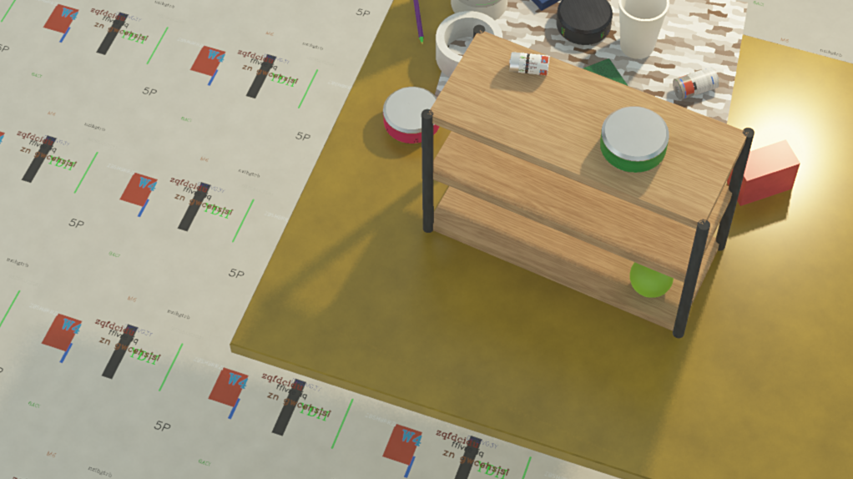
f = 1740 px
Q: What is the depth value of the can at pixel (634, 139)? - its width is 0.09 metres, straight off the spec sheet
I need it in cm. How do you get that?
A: Actual span ≈ 9.0 cm (your figure)
Edge pixels: (600, 139), (668, 139)
Apparent span = 668 - 600 = 68 px
Distance = focal length × actual span / apparent span = 1740 × 9.0 / 68 = 230.3 cm
